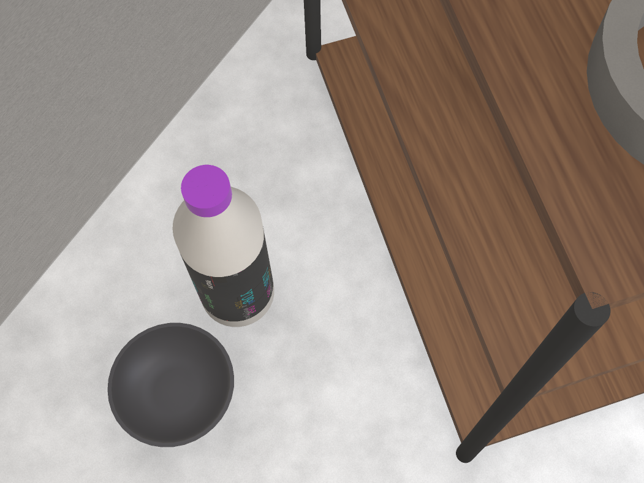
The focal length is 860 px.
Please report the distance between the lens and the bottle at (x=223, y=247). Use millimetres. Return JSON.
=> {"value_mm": 562}
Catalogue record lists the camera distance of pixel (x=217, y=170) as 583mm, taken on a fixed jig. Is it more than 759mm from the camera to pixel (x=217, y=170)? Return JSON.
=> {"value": false}
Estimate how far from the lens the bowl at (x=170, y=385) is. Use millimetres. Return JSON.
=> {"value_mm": 737}
